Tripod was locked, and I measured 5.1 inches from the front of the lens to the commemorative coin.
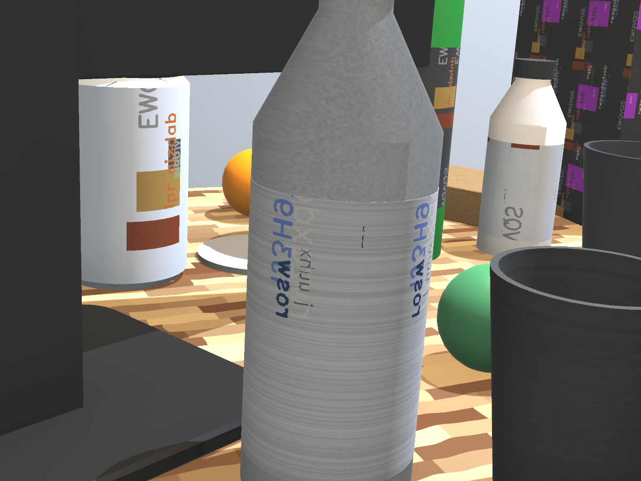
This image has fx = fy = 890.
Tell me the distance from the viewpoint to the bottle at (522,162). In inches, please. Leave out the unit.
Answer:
25.9
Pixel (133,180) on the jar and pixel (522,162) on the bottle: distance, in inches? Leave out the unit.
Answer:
11.4
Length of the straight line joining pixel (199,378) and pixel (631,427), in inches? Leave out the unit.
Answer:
7.8
